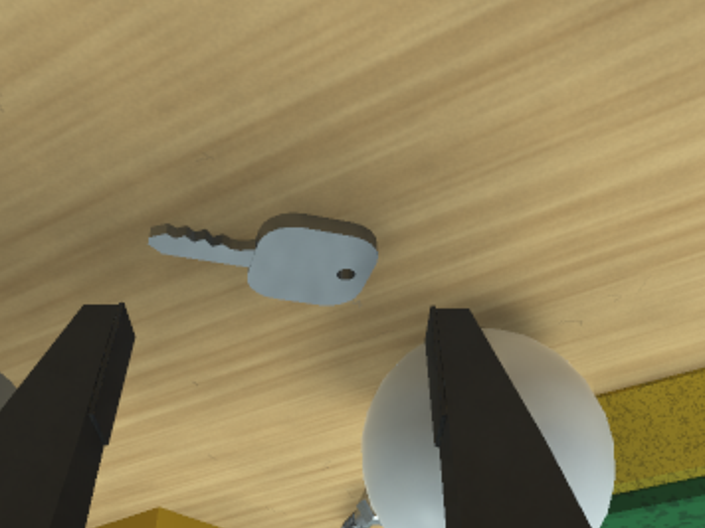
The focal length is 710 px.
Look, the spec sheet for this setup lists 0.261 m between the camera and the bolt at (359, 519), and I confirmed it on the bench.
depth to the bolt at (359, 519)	0.261 m
